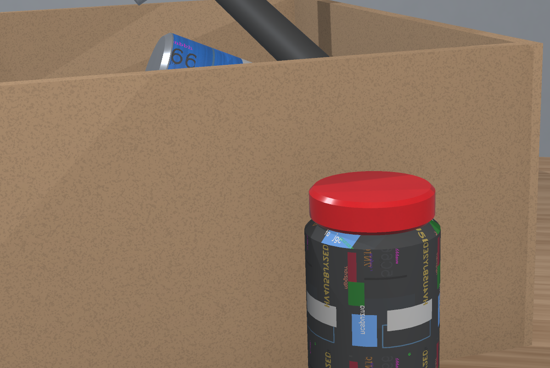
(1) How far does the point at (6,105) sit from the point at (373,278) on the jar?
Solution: 18 cm
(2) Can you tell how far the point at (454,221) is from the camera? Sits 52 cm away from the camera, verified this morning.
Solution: 52 cm
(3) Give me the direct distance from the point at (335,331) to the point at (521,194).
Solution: 14.9 cm
